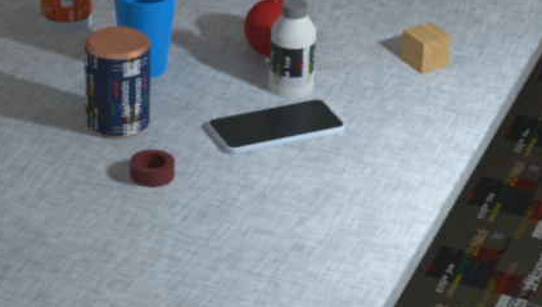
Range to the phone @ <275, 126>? Around 246 centimetres
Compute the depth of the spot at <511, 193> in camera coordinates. Around 359 centimetres
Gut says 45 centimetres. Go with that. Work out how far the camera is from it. Around 359 centimetres
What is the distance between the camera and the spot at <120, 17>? Around 252 centimetres
